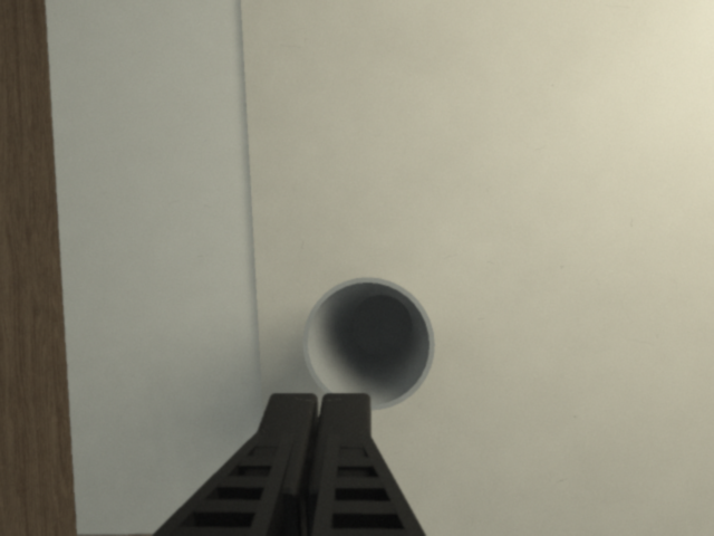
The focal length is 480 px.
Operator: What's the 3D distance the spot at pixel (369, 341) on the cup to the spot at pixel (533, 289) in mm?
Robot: Straight-line distance, the spot at pixel (369, 341) on the cup to the spot at pixel (533, 289): 134 mm.
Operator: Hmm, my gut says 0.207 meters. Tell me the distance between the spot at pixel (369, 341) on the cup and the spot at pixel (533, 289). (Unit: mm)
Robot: As the crow flies, the spot at pixel (369, 341) on the cup to the spot at pixel (533, 289) is 134 mm.
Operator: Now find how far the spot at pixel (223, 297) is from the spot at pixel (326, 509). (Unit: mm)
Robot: In the real scene, the spot at pixel (326, 509) and the spot at pixel (223, 297) are separated by 361 mm, point to point.
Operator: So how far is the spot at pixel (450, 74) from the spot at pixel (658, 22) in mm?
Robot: The segment joining the spot at pixel (450, 74) and the spot at pixel (658, 22) has a length of 158 mm.
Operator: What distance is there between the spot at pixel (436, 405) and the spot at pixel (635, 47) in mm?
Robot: A straight line from the spot at pixel (436, 405) to the spot at pixel (635, 47) would be 313 mm long.
